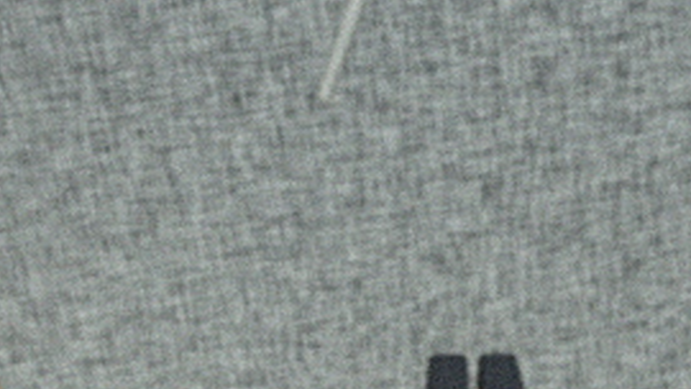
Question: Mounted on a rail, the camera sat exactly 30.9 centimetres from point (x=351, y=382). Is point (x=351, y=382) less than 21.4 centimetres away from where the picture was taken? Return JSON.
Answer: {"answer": false}

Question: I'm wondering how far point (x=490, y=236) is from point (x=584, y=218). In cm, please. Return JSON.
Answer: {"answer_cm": 3.6}

